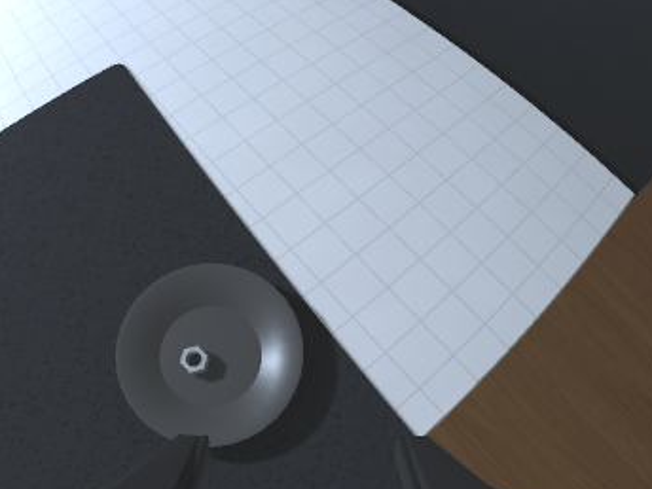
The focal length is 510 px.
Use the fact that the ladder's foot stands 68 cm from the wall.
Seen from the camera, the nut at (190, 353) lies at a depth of 38 cm.
